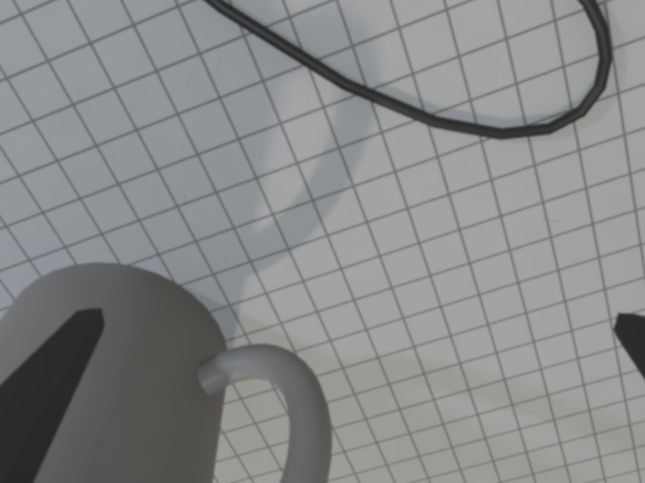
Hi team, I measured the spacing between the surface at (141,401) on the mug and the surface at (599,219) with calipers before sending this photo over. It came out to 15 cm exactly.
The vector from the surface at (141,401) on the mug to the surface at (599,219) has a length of 15 cm.
